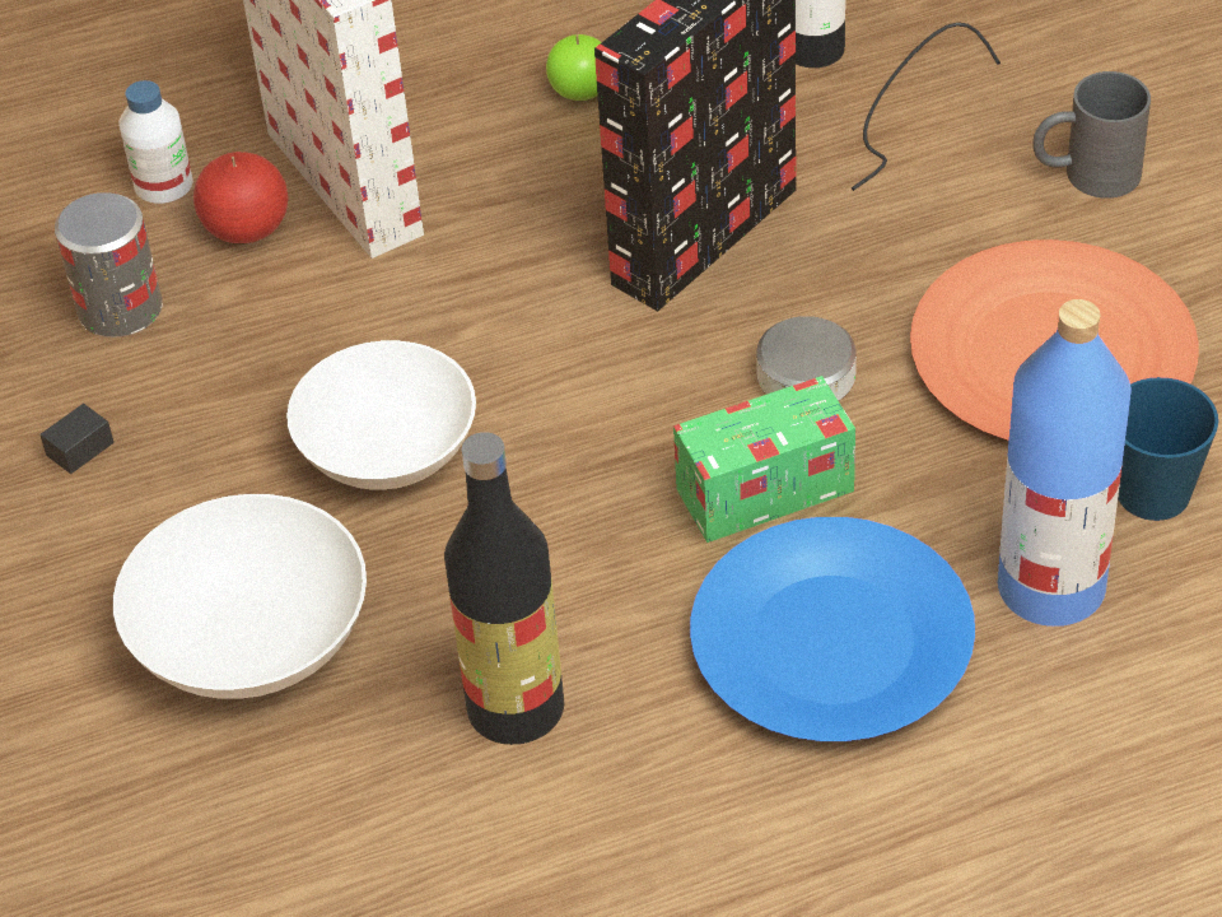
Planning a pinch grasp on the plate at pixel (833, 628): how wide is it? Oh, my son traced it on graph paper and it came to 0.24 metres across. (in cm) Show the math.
Physical size = 24.0 cm (as stated)
There's nothing to calculate: the width is 24.0 cm.
